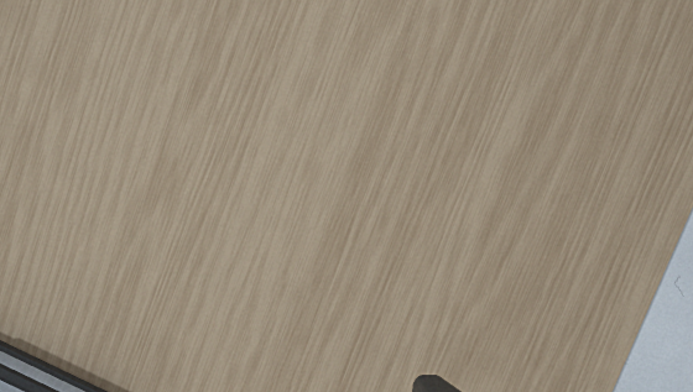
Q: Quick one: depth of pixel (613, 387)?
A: 26.1cm
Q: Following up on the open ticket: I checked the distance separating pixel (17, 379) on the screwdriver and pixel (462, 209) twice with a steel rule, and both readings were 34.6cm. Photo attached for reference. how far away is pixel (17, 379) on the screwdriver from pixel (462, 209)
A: 34.6cm
